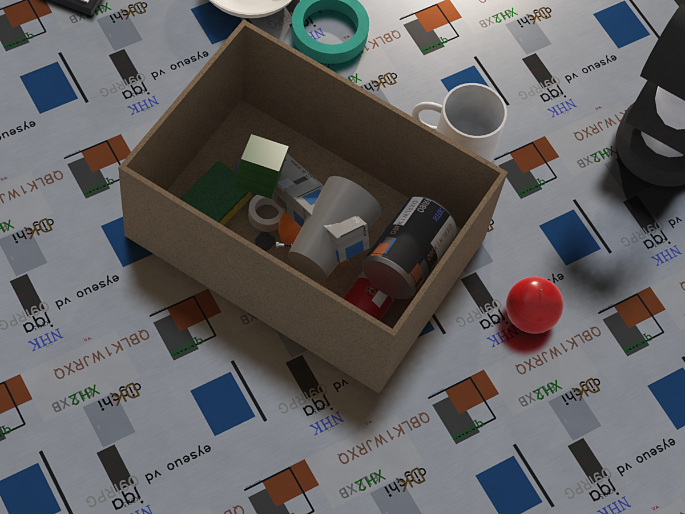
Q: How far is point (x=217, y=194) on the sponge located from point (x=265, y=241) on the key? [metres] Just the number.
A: 0.08
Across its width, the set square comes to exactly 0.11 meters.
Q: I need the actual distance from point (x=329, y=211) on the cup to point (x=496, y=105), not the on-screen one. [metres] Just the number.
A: 0.31
